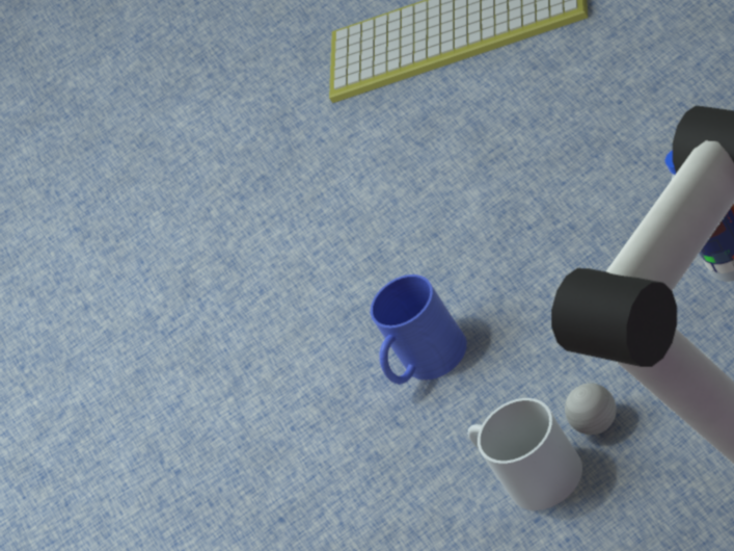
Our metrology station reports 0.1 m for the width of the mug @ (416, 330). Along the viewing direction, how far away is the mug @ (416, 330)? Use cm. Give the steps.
True span ≈ 10.0 cm (as stated)
Edge pixels: (383, 334), (454, 320)
Span in the image = √((454 − 383)² + (334 − 320)²) = 72 px
Focal length ≈ 3030 px
Distance = focal length × true span ÷ span in the image = 3030 × 10.0 ÷ 72 = 420.8 cm
